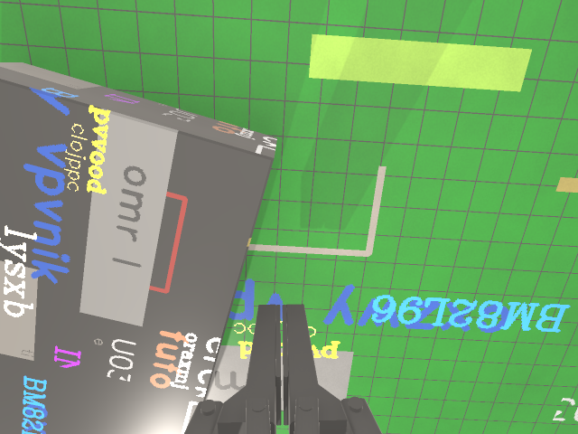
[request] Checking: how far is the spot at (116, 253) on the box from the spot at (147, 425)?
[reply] Approx. 9 cm
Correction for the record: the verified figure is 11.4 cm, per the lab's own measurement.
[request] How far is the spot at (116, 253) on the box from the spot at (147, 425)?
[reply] 11.4 cm
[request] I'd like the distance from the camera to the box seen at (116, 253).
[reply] Approx. 18 cm
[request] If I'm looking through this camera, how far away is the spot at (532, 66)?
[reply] Approx. 19.4 cm
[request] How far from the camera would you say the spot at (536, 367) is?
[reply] Approx. 27 cm
